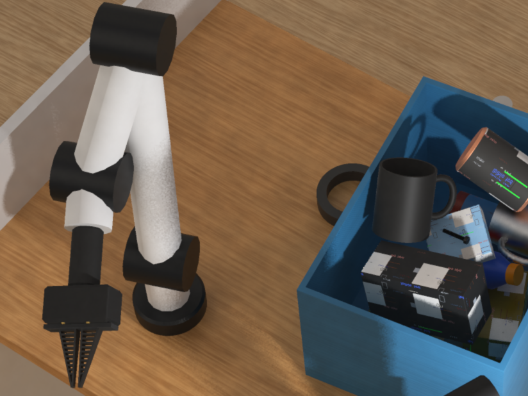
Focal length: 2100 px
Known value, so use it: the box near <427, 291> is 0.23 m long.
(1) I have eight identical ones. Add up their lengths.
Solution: 1.84 m.
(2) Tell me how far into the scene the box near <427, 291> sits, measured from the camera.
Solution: Roughly 3.57 m.
